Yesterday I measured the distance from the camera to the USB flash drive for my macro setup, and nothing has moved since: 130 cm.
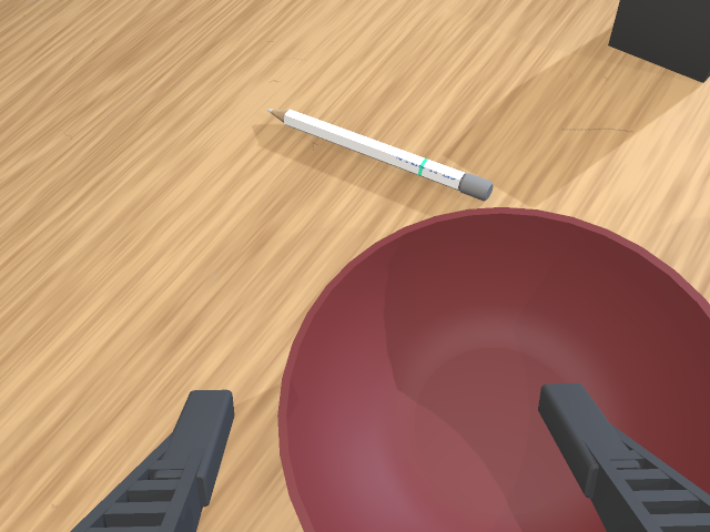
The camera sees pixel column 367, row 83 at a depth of 31 cm.
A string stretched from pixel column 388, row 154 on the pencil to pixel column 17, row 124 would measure 25 cm.
